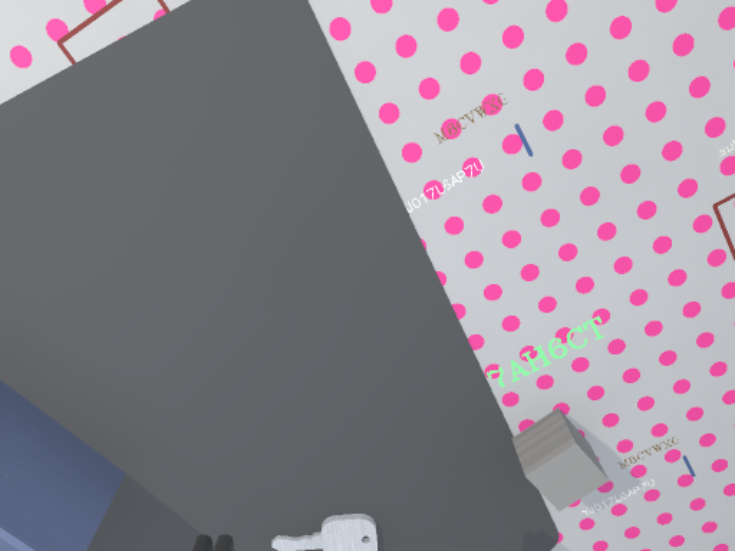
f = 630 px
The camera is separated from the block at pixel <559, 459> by 23 centimeters.
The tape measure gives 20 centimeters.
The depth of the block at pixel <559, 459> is 20 centimeters.
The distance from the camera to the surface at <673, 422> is 21.9 centimeters.
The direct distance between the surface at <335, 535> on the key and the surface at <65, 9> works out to 19.3 centimeters.
